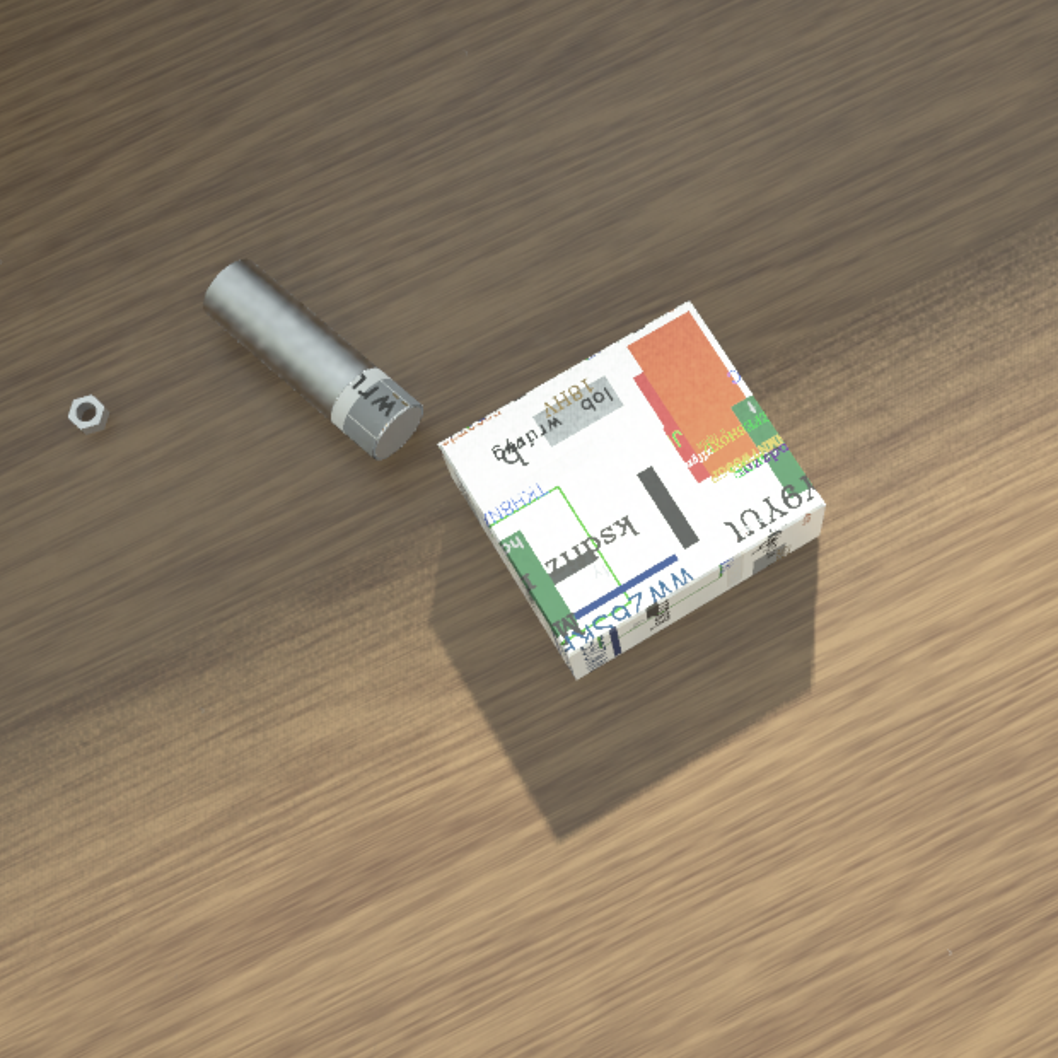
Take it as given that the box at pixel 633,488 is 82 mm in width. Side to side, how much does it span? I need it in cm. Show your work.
True span ≈ 8.2 cm (your figure)
No estimate is needed, so the answer is 8.2 cm.
